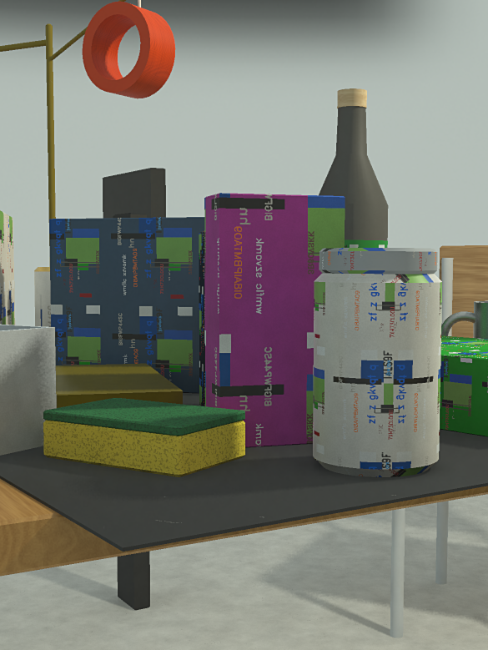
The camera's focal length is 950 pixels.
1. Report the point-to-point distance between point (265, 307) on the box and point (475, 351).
That's roughly 193 millimetres.
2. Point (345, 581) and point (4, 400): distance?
They're about 1910 millimetres apart.
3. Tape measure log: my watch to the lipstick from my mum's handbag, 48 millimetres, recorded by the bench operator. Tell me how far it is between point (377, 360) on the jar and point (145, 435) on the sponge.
My estimate is 144 millimetres.
